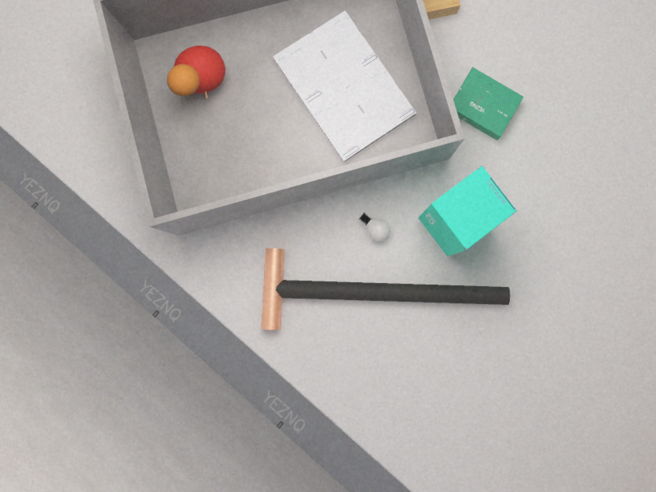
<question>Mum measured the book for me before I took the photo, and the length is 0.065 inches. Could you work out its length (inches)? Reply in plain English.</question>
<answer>About 7.2 inches, going by the photo. Is 0.065 inches a typo?</answer>
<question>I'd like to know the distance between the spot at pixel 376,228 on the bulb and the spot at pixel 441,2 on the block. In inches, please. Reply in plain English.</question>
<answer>Around 13.3 inches.</answer>
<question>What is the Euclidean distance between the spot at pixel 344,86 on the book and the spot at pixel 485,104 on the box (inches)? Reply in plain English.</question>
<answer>That's roughly 8.1 inches.</answer>
